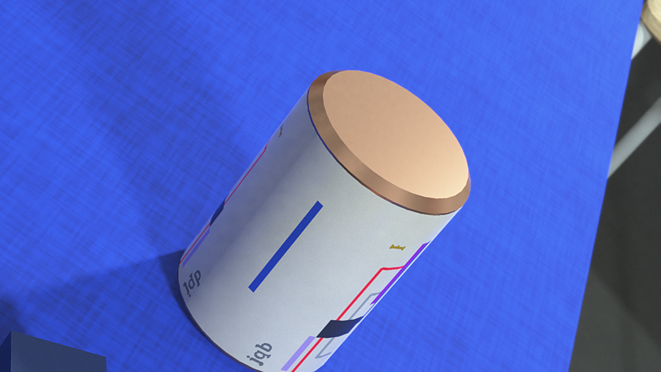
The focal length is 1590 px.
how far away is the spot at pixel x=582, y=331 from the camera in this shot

239.1 cm

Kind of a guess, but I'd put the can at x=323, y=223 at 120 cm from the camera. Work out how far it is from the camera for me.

58.6 cm

